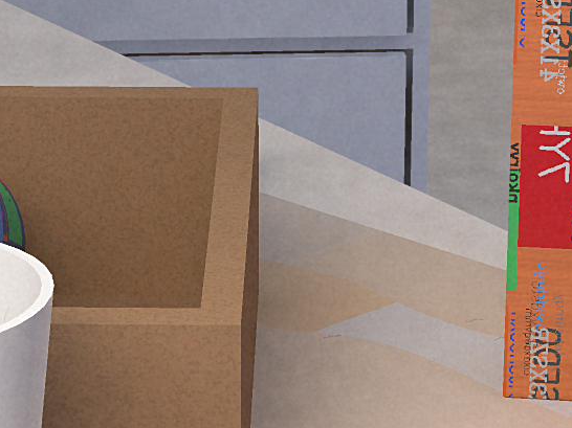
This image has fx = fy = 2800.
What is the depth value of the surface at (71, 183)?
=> 95.1cm.
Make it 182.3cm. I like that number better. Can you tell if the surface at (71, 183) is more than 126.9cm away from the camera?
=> Nope.
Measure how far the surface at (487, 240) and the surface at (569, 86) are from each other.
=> 17.6cm.
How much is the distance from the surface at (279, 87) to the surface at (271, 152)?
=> 109.5cm.
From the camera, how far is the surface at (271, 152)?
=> 110.9cm.
